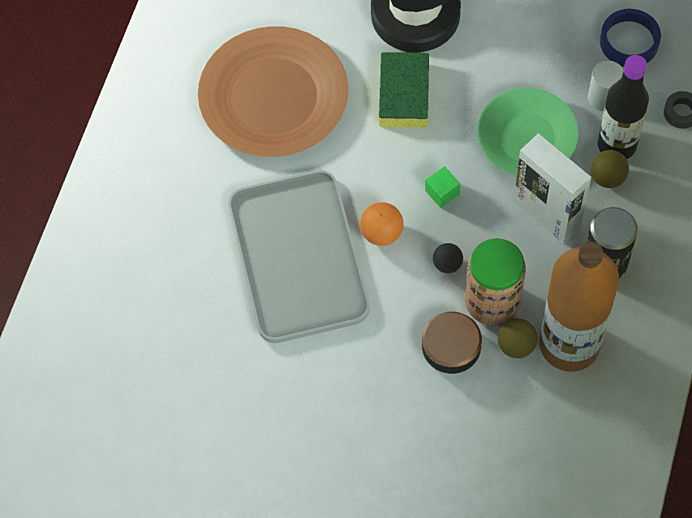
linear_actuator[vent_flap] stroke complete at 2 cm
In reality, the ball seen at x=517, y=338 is 6 cm wide.
